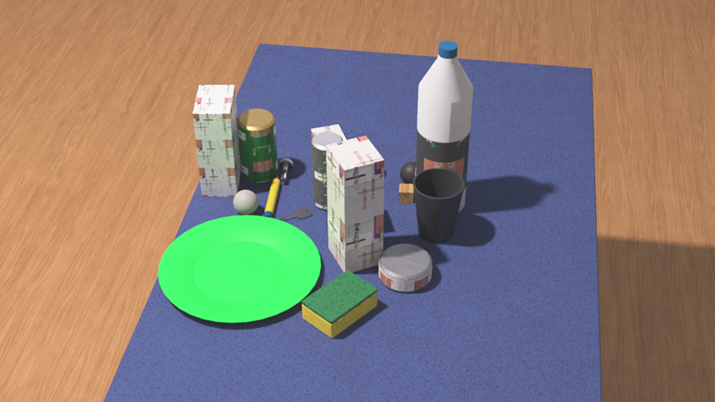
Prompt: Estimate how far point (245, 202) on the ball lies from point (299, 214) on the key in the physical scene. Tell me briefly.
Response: approx 0.1 meters

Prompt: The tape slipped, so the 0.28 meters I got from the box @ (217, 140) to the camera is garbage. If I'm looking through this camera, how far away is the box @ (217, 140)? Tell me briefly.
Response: Its depth is about 1.88 meters.

